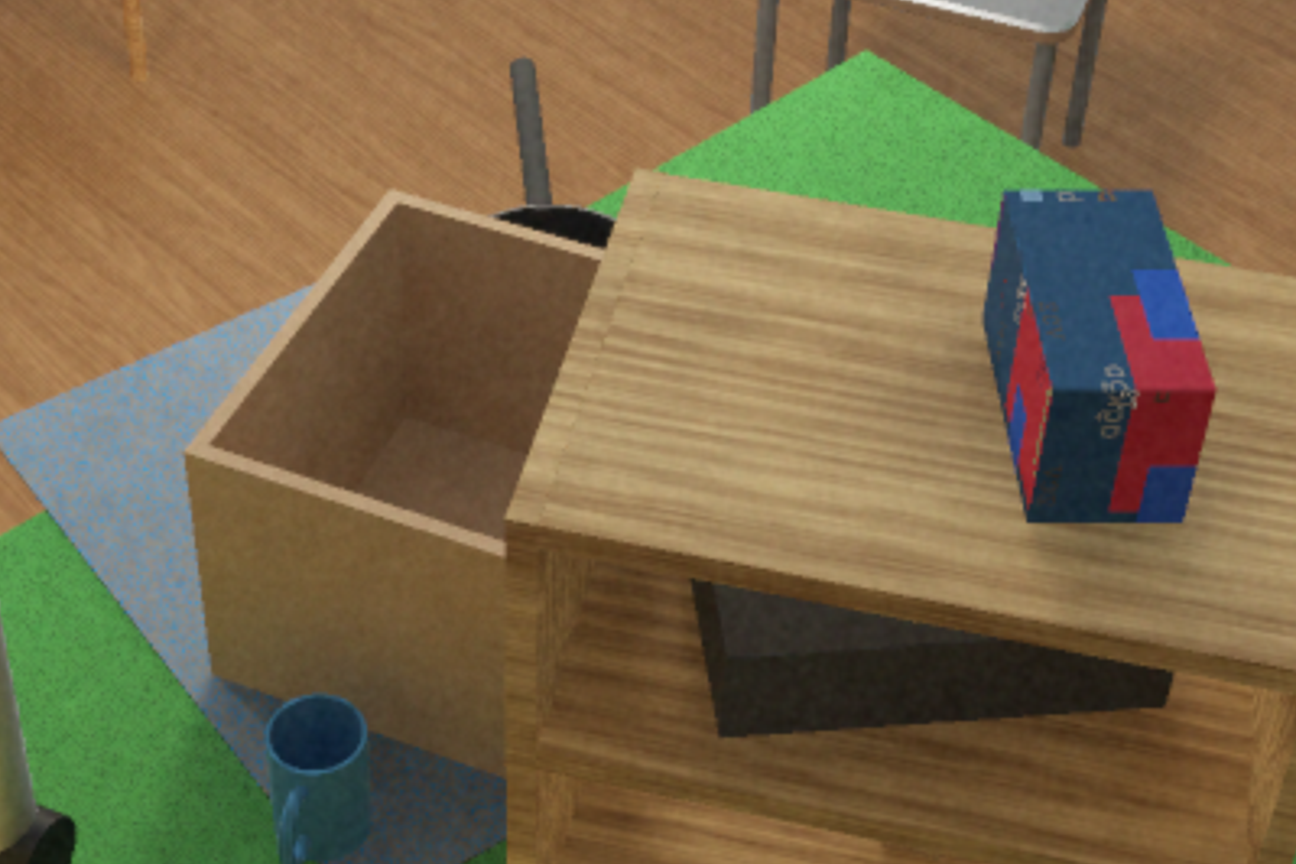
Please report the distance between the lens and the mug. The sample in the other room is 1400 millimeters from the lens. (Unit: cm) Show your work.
Physical size ≈ 6.4 cm
Edge pixels: (270, 785), (370, 775)
Size in the image = sqrt((370 - 270)^2 + (785 - 775)^2) = 100 px
Focal length ≈ 2420 px
Depth = focal length * physical size / size in the image = 2420 * 6.4 / 100 = 154.9 cm
